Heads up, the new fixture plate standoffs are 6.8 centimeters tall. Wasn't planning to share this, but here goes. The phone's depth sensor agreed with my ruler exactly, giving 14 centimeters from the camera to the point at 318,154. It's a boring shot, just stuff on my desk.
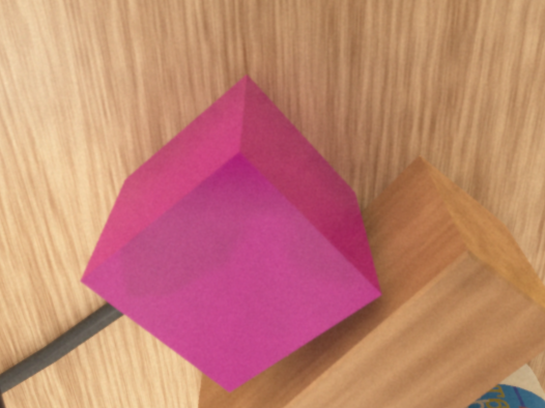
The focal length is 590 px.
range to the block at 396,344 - 11.8 centimeters
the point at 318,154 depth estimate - 14 centimeters
